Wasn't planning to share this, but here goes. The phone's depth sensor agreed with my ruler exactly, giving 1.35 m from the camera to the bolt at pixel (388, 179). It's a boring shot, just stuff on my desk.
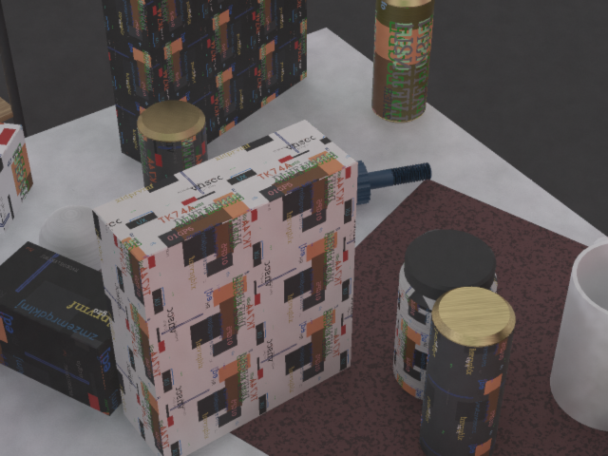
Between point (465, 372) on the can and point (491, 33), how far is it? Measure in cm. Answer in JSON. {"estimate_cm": 297.4}
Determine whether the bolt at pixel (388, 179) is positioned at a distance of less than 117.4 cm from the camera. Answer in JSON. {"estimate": false}
